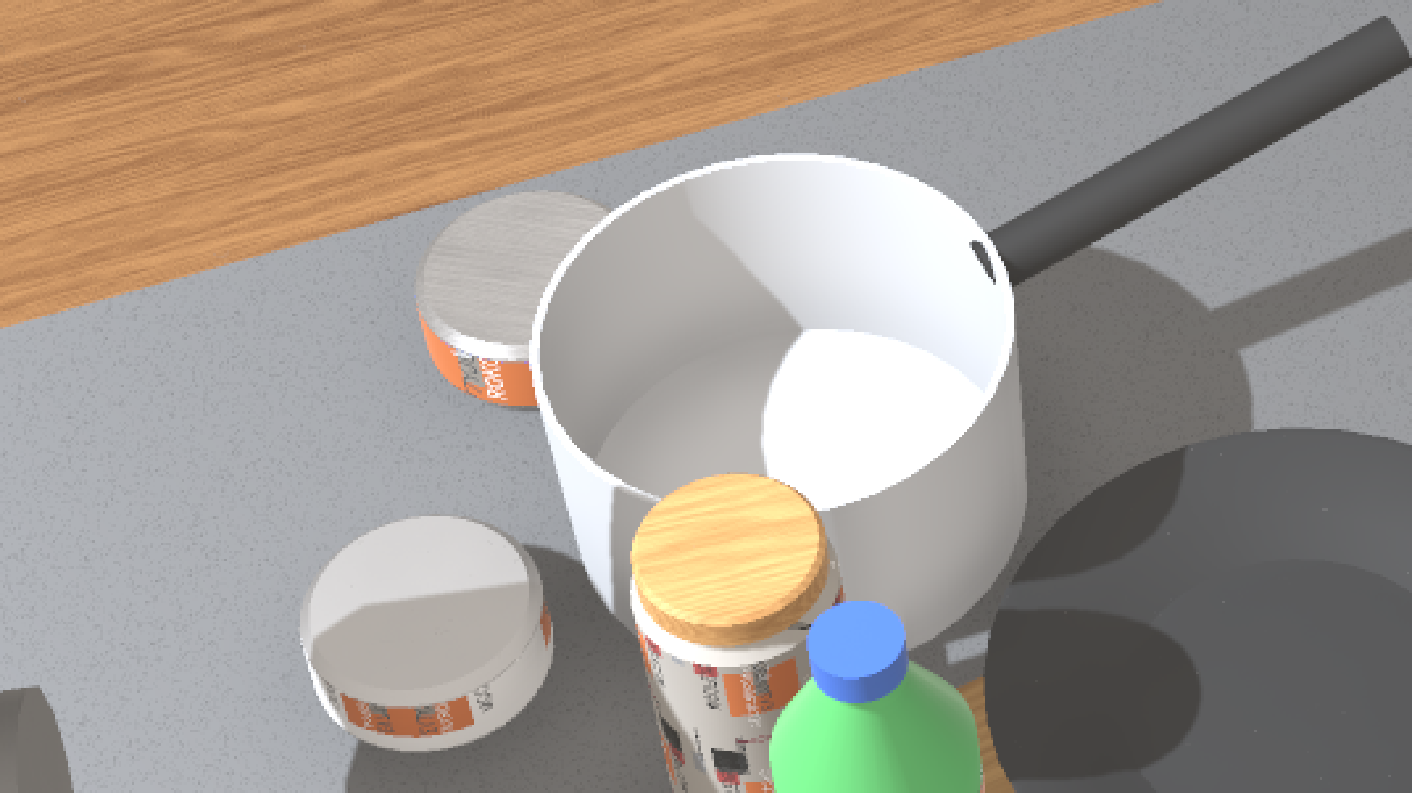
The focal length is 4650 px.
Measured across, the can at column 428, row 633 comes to 0.3 ft.
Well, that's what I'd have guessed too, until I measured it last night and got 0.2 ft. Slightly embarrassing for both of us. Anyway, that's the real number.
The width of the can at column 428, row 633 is 0.2 ft.
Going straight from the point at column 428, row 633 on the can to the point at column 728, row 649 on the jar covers 0.4 ft.
